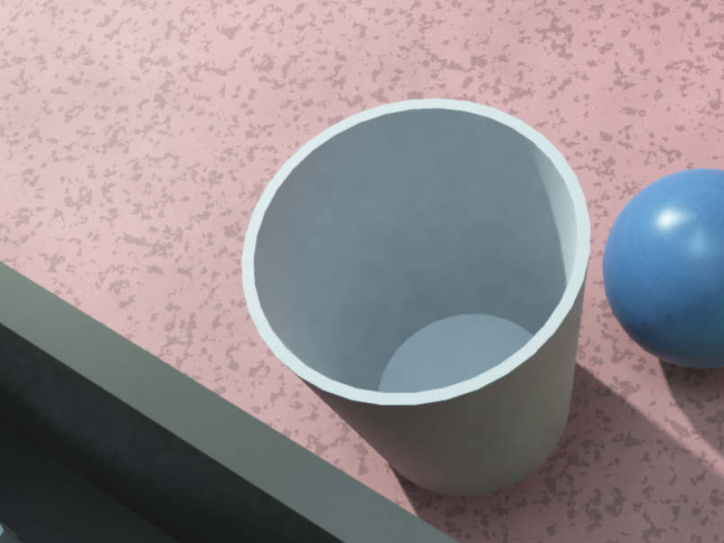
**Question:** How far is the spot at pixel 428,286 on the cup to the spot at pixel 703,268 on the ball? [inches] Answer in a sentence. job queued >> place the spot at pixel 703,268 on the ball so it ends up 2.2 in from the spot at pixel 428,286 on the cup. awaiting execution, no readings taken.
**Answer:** The distance from the spot at pixel 428,286 on the cup to the spot at pixel 703,268 on the ball is 3.5 in.

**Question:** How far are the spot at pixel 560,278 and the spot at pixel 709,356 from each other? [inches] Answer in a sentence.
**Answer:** A straight line from the spot at pixel 560,278 to the spot at pixel 709,356 would be 1.8 in long.

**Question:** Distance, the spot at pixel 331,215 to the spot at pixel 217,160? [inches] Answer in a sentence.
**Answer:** The segment joining the spot at pixel 331,215 and the spot at pixel 217,160 has a length of 4.6 in.

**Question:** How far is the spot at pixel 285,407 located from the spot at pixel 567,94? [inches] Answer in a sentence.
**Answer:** The distance from the spot at pixel 285,407 to the spot at pixel 567,94 is 5.5 in.

